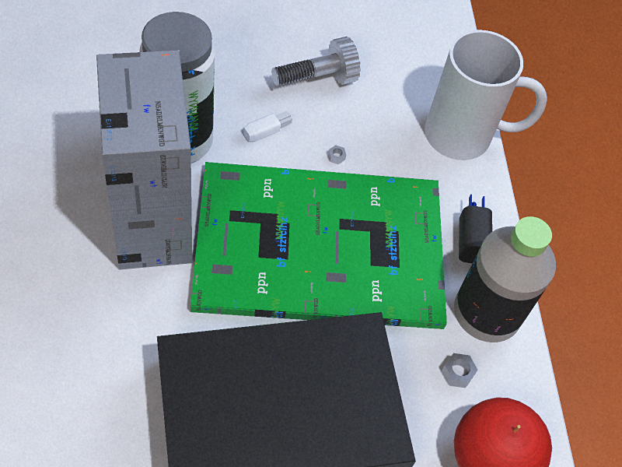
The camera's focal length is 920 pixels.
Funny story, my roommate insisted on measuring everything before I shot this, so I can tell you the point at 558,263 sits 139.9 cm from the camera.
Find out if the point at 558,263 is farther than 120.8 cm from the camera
Yes.
